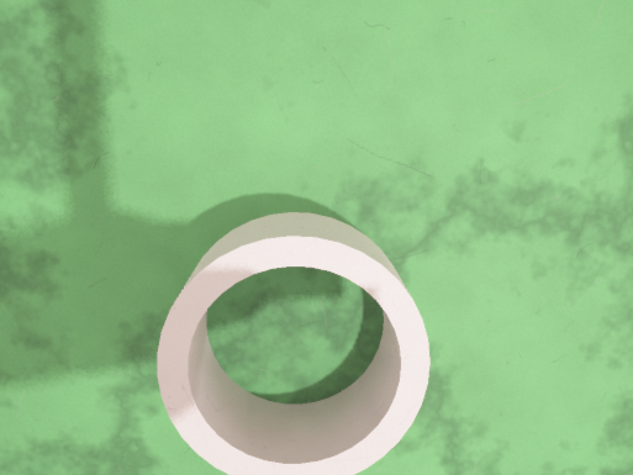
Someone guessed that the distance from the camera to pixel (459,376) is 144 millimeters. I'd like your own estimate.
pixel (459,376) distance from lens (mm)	280
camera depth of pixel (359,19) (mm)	248
